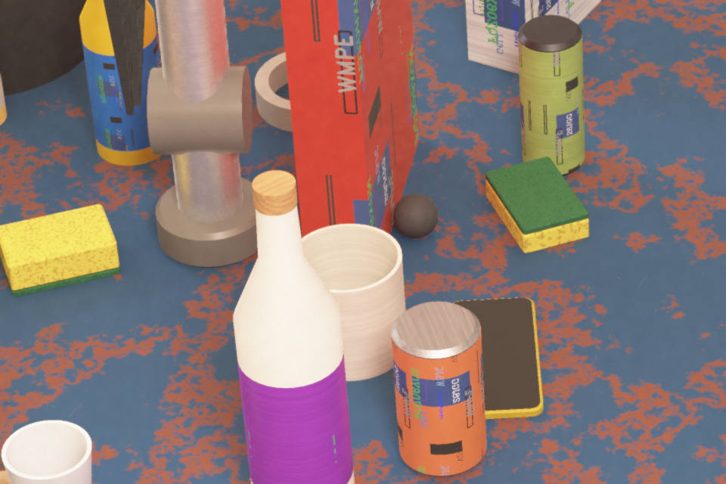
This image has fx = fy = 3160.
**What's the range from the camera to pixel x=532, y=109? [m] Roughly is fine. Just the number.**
2.6

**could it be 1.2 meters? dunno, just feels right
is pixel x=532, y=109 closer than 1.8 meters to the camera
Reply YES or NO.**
NO.

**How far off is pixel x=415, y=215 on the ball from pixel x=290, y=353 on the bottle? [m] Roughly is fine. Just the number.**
0.4

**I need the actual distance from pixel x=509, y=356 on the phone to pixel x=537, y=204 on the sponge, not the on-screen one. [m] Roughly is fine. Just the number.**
0.2

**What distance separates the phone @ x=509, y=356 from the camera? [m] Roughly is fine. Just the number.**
2.5

